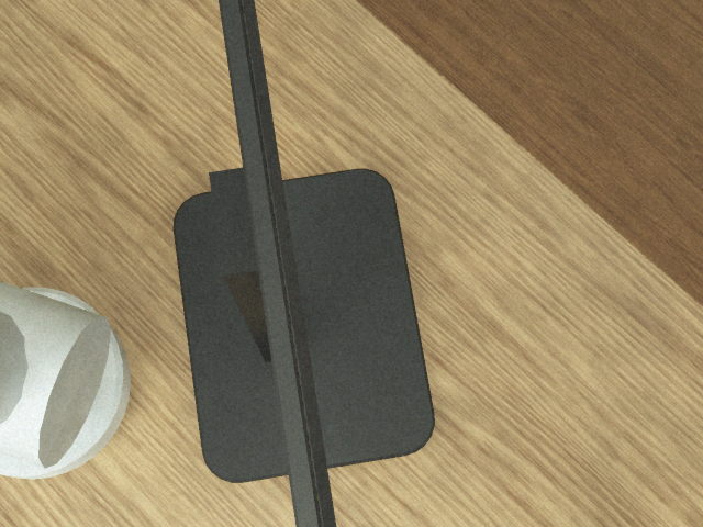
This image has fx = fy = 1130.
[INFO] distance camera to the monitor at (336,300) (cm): 83.5
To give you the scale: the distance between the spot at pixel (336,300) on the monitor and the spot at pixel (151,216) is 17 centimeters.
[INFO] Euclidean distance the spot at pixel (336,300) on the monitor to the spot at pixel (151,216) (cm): 17
